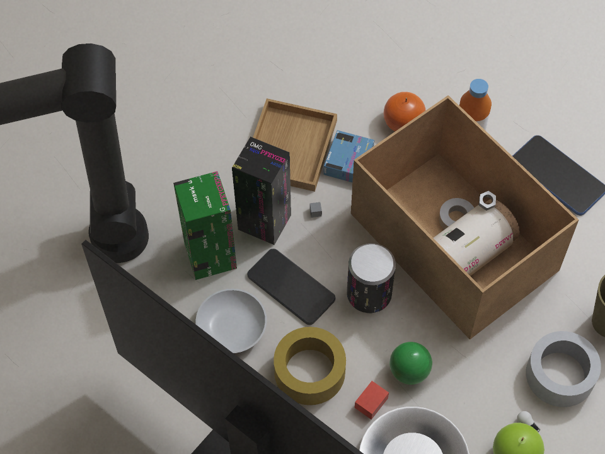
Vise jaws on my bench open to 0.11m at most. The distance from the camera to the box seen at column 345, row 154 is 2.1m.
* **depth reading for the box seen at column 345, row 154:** 2.1m.
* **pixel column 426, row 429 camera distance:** 1.88m.
